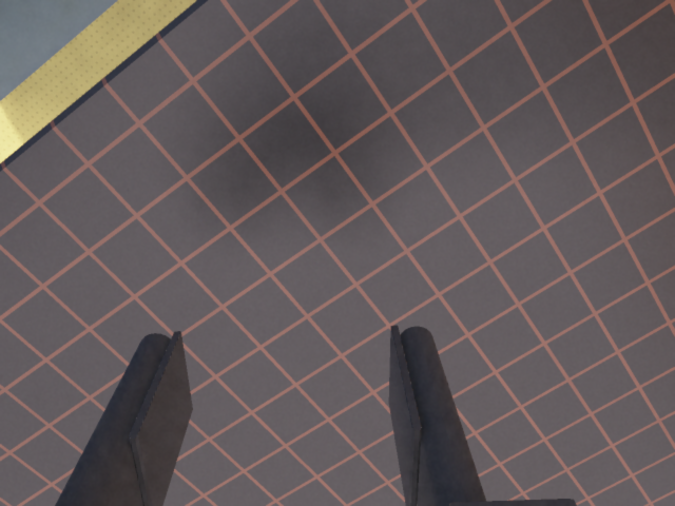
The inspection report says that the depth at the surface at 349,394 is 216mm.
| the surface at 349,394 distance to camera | 216mm |
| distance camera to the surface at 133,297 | 194mm |
